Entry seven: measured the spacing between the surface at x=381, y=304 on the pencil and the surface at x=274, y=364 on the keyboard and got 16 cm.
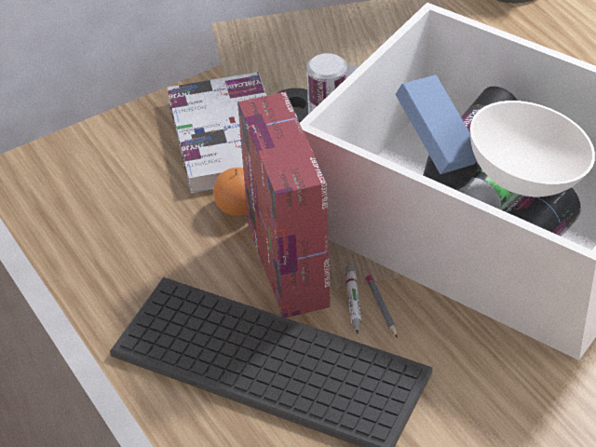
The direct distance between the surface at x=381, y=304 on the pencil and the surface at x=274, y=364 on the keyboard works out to 16 cm.
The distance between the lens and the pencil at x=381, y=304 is 165 cm.
